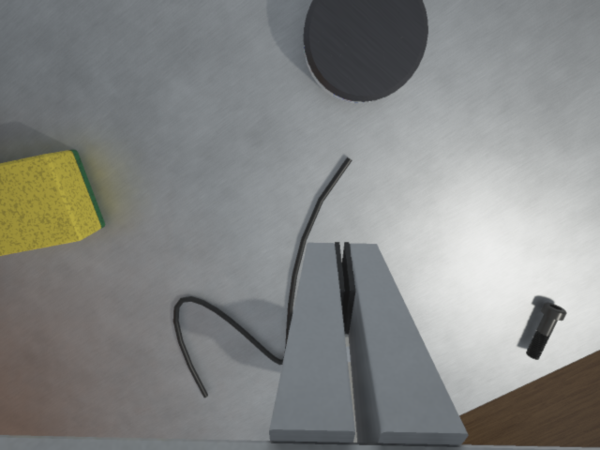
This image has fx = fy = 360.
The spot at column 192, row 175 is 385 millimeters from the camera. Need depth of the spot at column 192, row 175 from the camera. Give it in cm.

38.5 cm

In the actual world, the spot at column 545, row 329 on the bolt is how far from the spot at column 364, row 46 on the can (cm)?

37.1 cm

